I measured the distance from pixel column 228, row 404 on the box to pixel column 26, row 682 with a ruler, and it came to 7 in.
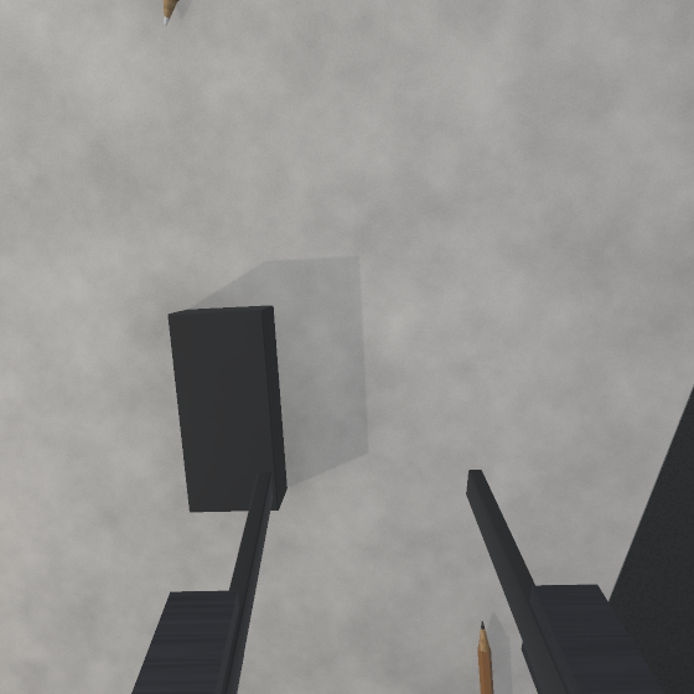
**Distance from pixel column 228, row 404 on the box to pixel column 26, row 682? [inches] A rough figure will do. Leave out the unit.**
7

